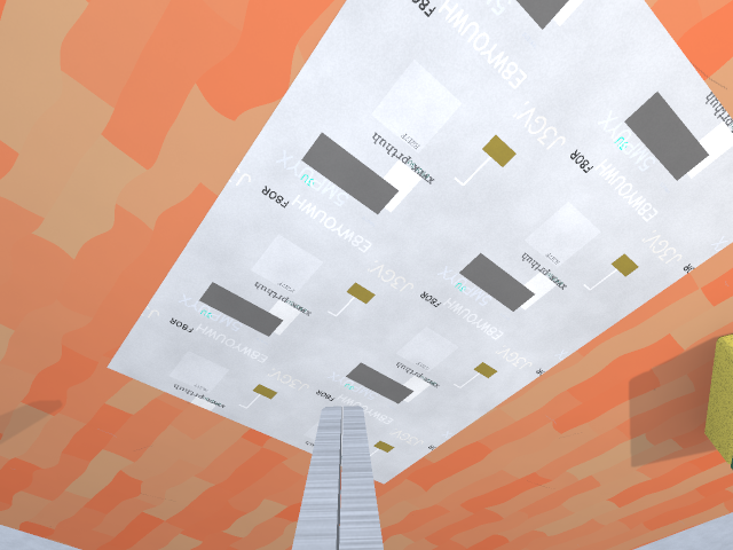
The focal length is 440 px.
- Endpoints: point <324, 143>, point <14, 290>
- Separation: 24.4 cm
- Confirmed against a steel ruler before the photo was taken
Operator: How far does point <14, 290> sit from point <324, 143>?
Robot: From point <324, 143> to point <14, 290> it is 24.4 cm.
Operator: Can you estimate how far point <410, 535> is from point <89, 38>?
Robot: Straight-line distance, point <89, 38> to point <410, 535>: 56.1 cm.
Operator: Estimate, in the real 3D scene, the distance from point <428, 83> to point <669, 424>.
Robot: From point <428, 83> to point <669, 424> it is 39.3 cm.
